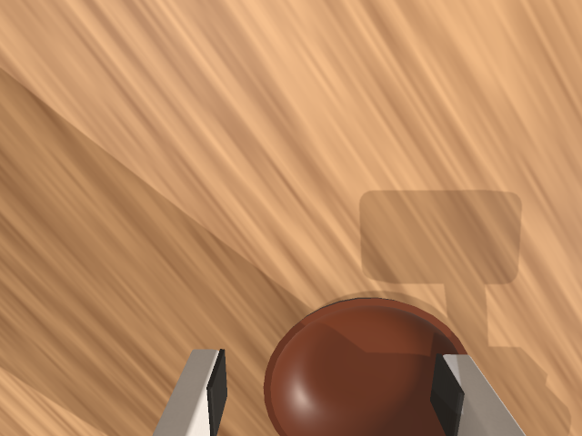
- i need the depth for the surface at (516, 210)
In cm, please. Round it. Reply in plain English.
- Depth: 15 centimeters.
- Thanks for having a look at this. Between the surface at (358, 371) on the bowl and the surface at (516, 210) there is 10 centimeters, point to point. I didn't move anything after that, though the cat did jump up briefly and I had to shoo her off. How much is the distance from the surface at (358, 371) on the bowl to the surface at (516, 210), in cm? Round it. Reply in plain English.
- You said it's 10 centimeters.
